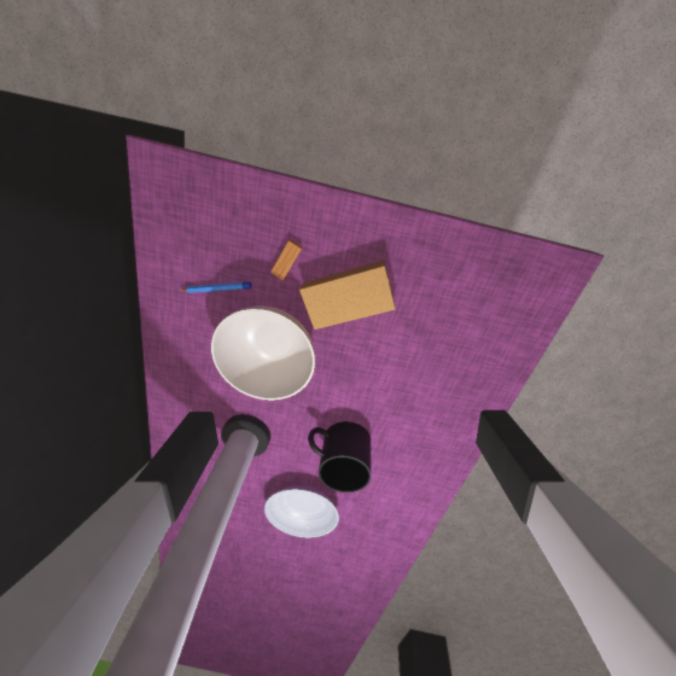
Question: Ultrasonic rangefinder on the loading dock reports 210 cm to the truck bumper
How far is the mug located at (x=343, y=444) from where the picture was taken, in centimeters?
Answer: 52.5

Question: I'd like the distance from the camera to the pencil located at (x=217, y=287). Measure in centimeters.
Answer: 46.7

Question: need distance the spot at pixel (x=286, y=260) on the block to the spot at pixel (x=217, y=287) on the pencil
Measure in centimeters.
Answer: 11.4

